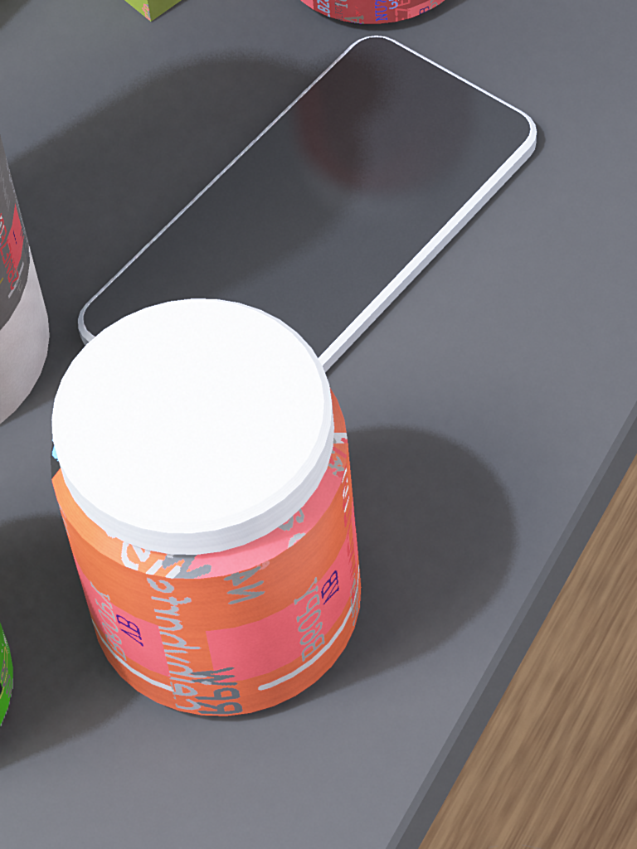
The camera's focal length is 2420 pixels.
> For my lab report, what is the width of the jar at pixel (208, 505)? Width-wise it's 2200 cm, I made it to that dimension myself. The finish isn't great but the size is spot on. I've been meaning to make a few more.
I think there's been a mix-up: it looks like 7.8 cm, not 2200 cm.
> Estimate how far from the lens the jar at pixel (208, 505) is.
~61.9 cm.
